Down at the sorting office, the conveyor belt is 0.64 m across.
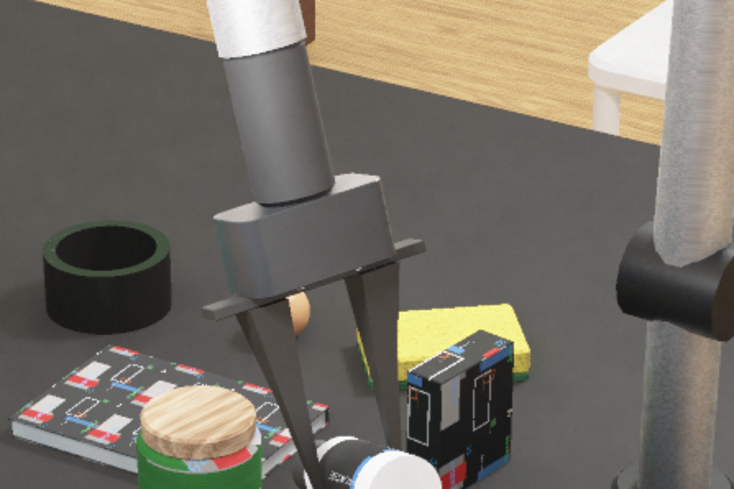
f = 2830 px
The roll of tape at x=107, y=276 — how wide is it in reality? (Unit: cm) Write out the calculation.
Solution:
Distance from the camera ≈ 209.3 cm
Edge pixels: (45, 279), (170, 275)
Apparent span = sqrt((170 - 45)^2 + (279 - 275)^2) = 125 px
Actual span = distance from the camera * apparent span / focal length = 209.3 * 125 / 2830 = 9.2 cm
